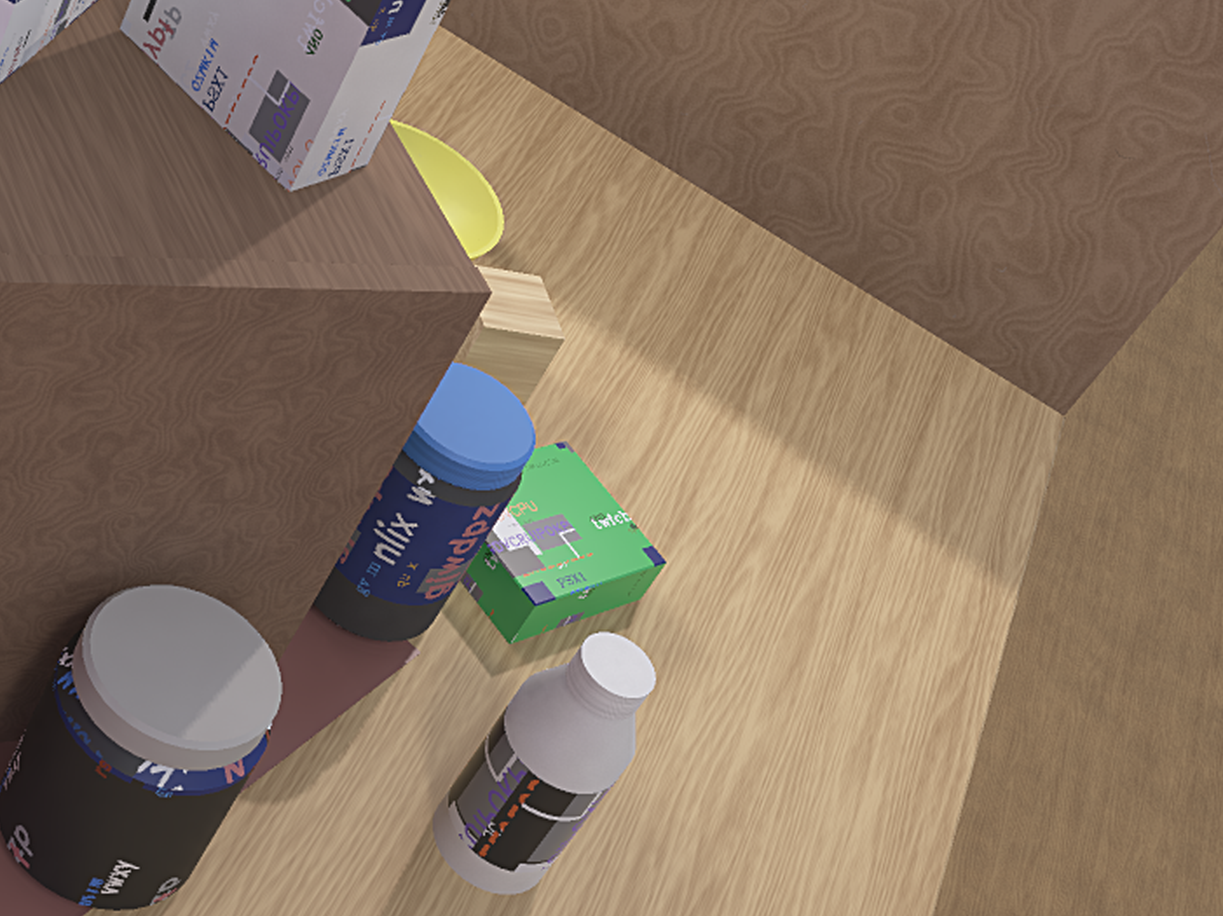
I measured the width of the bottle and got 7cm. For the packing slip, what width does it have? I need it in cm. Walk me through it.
True size ≈ 7.0 cm (your figure)
There's nothing to calculate: the width is 7.0 cm.
